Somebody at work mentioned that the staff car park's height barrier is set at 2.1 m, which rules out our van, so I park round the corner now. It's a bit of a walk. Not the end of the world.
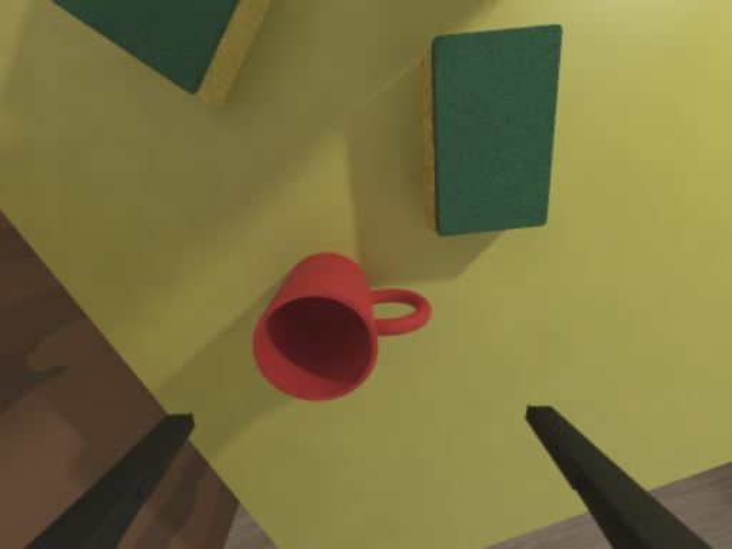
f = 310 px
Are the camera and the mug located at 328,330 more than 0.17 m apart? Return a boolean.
True
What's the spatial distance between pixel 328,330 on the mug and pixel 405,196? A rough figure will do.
0.12 m.
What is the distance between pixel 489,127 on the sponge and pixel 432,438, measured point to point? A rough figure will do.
0.26 m.
